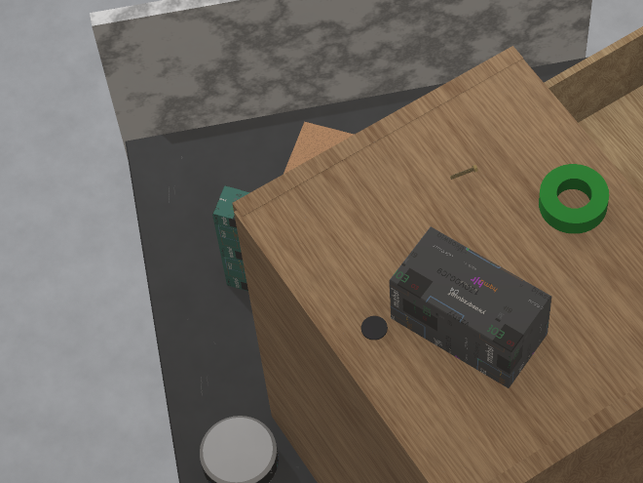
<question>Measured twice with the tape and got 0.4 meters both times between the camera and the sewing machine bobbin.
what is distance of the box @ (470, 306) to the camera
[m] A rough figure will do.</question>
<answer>1.6 meters.</answer>
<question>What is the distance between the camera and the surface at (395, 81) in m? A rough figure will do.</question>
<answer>2.4 meters.</answer>
